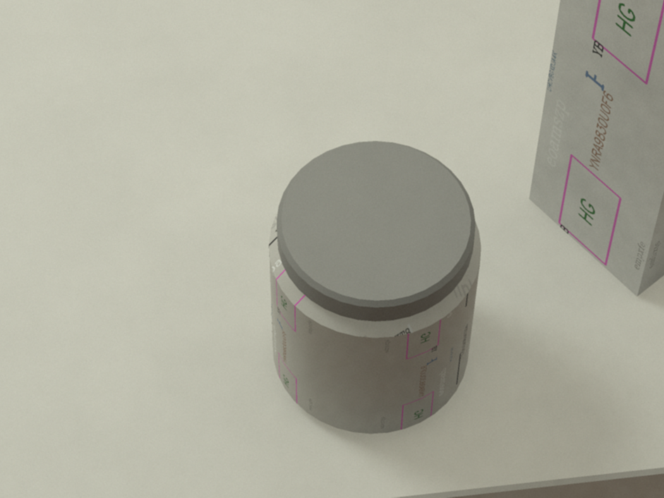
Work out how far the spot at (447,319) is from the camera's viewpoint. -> 83.3cm
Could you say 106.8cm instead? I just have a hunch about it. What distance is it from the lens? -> 83.3cm
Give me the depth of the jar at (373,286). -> 81.3cm
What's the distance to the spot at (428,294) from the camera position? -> 81.3cm
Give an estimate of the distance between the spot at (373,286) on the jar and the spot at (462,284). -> 4.2cm
